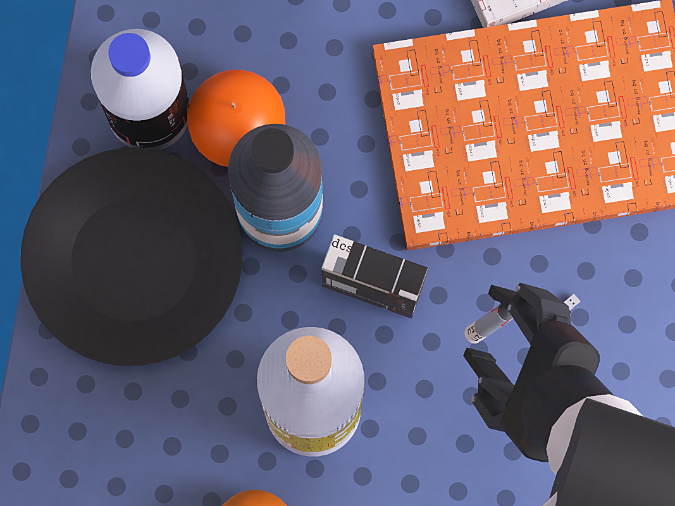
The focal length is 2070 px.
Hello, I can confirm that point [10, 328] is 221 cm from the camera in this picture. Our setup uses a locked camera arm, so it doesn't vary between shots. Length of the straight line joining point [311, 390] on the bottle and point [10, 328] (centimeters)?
95 cm.
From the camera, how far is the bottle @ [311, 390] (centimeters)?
132 cm.
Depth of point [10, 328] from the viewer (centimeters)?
221 cm.
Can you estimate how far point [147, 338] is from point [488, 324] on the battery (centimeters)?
27 cm.
